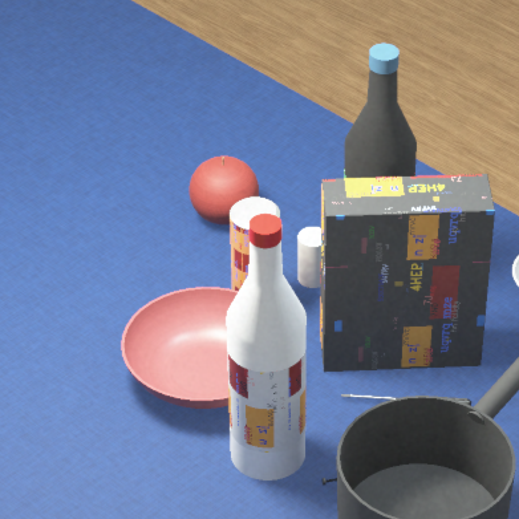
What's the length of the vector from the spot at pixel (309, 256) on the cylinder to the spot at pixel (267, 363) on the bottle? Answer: roughly 0.32m
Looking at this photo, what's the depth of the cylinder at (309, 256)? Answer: roughly 2.15m
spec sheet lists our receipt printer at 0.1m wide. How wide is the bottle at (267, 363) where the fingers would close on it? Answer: roughly 0.07m
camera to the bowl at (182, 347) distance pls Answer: roughly 2.11m
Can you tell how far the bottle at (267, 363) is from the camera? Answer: roughly 1.86m
